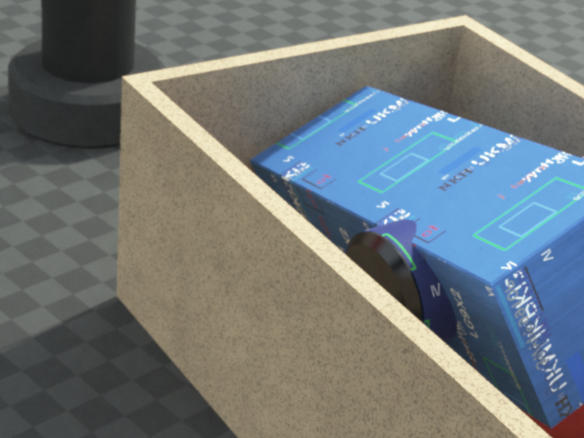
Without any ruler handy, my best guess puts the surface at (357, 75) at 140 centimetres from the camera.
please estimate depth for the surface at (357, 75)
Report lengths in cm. 66
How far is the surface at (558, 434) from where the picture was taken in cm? 56.4
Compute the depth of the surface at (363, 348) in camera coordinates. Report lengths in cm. 47.2
